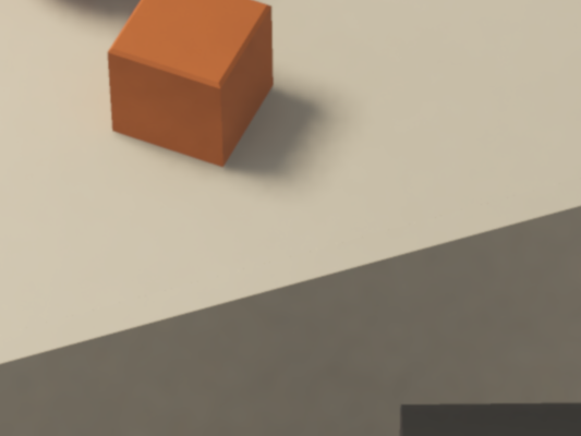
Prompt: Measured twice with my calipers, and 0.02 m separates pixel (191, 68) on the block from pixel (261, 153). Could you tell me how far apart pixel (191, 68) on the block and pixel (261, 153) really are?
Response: 0.02 m.

